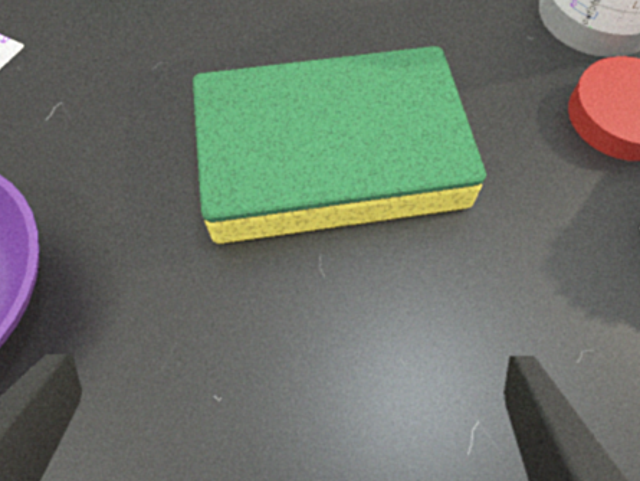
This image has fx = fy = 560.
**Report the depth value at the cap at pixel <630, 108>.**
approximately 247 millimeters

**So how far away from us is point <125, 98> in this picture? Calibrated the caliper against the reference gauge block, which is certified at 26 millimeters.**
approximately 268 millimeters

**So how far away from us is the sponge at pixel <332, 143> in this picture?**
approximately 226 millimeters

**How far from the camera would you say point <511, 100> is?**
approximately 267 millimeters

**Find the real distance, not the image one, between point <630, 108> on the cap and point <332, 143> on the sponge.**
approximately 138 millimeters

